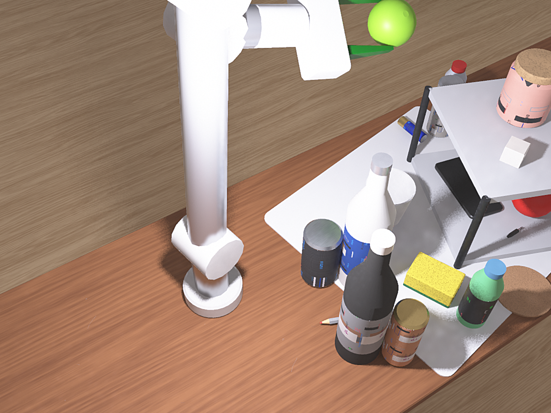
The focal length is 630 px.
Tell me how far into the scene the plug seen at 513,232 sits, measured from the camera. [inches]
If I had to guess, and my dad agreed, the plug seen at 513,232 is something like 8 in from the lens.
Roughly 45.7 in.
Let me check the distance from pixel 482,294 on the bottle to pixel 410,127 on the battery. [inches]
Roughly 18.4 in.
